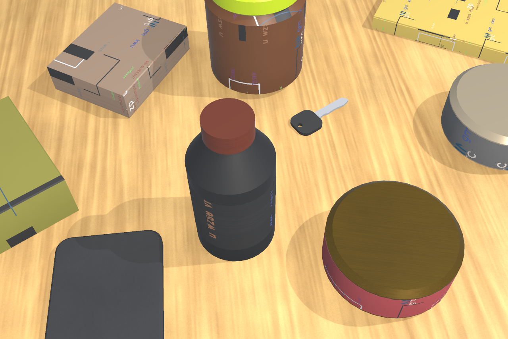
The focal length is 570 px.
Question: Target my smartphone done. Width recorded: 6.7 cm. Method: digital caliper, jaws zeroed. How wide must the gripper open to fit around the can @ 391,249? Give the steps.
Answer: Depth ~ 34.9 cm
Endpoints: (327, 217), (453, 280)
Apparent size = sqrt((453 - 327)**2 + (280 - 217)**2) = 141 px
Real size = depth * apparent size / focal length = 34.9 * 141 / 570 = 8.6 cm
